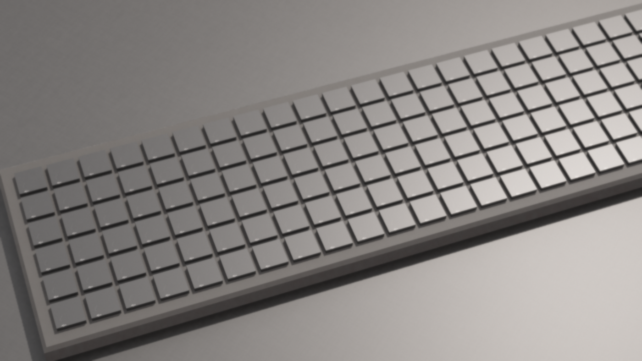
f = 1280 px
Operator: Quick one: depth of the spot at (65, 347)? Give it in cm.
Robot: Roughly 67.6 cm.
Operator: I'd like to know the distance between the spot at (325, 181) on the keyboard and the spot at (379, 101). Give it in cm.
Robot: Roughly 7 cm.
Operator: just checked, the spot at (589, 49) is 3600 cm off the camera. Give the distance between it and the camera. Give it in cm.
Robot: That 3600 cm doesn't fit this picture. I'd estimate 80.9 cm.
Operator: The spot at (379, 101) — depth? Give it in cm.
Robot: Roughly 78.2 cm.
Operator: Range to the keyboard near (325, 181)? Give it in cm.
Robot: Roughly 74.4 cm.
